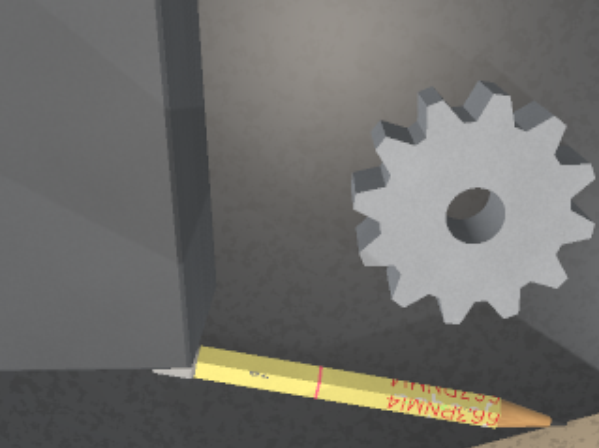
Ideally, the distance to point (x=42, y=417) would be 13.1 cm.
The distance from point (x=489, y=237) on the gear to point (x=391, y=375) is 5.2 cm.
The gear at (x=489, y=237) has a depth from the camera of 16.5 cm.
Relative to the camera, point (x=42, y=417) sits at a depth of 20.3 cm.
